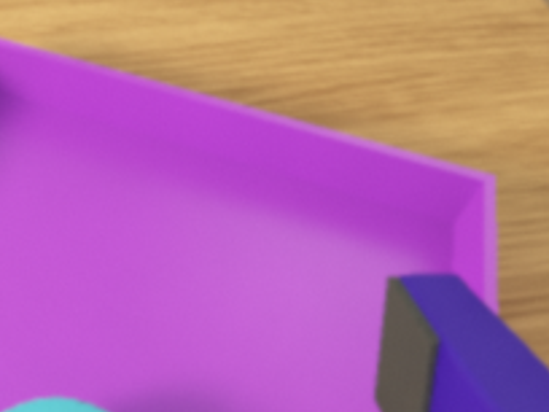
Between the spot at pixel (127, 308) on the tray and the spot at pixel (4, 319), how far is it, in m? approx 0.042 metres
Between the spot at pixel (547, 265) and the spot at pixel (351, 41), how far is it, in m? Just about 0.127 metres.
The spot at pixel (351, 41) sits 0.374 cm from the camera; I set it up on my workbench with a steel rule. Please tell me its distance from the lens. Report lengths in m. That 0.374 cm doesn't fit this picture. I'd estimate 0.374 metres.
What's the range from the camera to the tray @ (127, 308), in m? I'd say 0.265 metres.
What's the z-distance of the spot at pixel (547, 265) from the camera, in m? Its depth is about 0.322 metres.
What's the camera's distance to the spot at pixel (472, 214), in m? About 0.301 metres.
